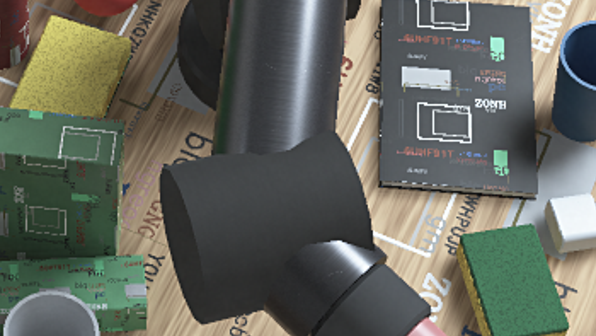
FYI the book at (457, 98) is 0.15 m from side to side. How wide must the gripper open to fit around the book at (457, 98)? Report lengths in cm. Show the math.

True size ≈ 15.0 cm (from the question)
No estimate is needed, so the answer is 15.0 cm.
